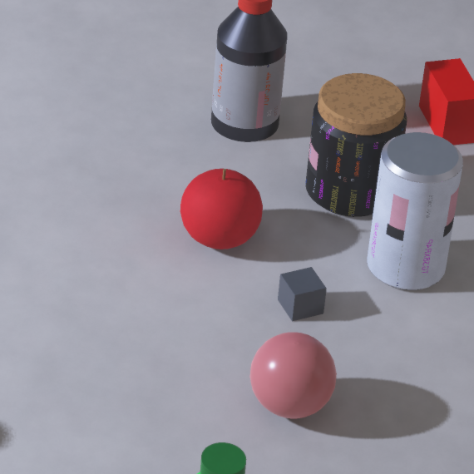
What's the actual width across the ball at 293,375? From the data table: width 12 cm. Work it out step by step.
True size ≈ 12.0 cm (from the question)
Answer: 12.0 cm
